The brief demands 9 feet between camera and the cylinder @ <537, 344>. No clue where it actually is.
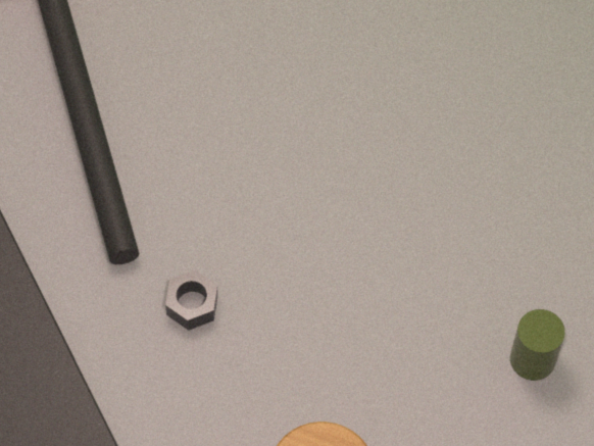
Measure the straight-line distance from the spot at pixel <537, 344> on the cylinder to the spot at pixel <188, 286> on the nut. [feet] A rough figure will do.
My estimate is 1 foot.

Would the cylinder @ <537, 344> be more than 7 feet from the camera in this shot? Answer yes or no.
no

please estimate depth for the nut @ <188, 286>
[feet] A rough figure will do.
About 5 feet from the camera.

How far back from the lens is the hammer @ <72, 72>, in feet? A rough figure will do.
The hammer @ <72, 72> sits about 5 feet away.

